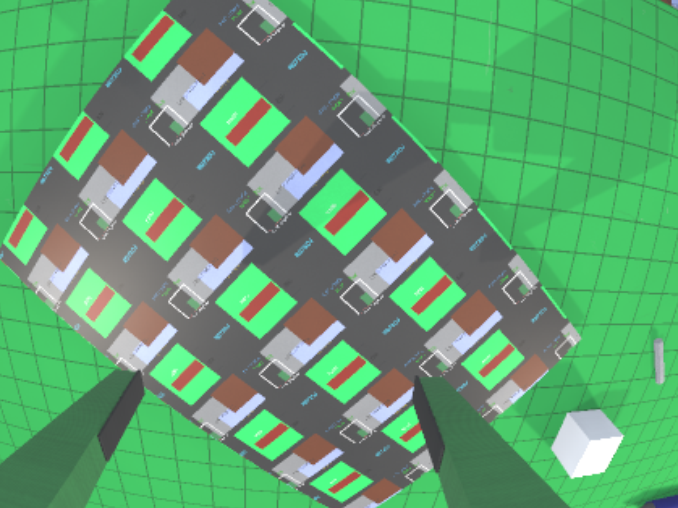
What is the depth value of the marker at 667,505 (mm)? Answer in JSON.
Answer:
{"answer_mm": 261}
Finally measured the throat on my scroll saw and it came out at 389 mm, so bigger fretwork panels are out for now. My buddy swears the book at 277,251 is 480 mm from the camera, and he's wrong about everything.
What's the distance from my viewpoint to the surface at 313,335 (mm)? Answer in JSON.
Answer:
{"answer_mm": 178}
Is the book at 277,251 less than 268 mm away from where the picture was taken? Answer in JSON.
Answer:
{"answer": true}
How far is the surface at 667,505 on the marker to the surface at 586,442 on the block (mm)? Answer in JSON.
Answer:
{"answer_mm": 204}
